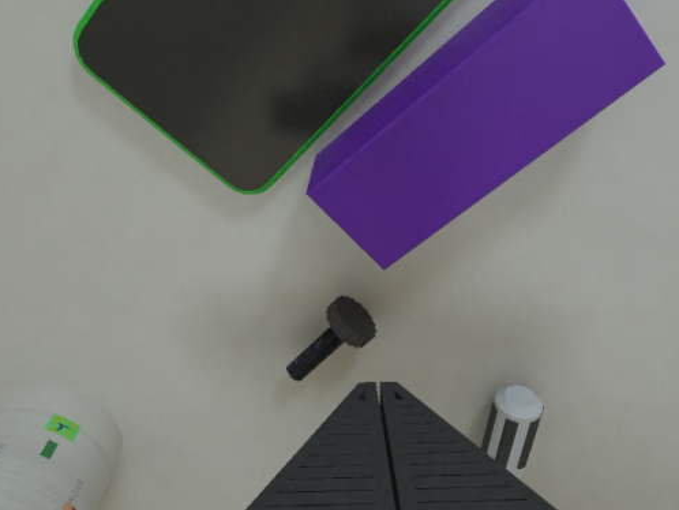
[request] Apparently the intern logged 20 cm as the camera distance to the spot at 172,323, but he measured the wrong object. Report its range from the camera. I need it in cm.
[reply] Approx. 25.3 cm
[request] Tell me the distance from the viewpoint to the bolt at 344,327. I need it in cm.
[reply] Approx. 22.5 cm
